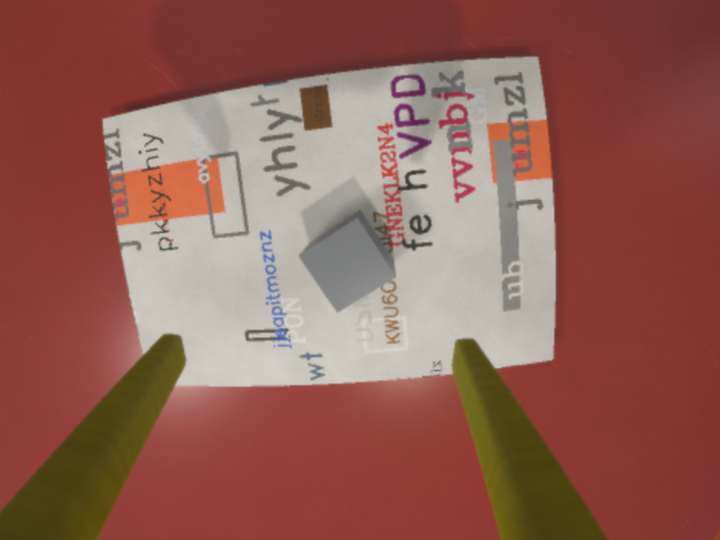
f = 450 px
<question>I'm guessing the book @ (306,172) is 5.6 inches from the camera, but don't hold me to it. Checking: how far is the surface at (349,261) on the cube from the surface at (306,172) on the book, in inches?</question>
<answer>Around 1.9 inches.</answer>
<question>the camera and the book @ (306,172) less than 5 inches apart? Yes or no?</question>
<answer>No.</answer>
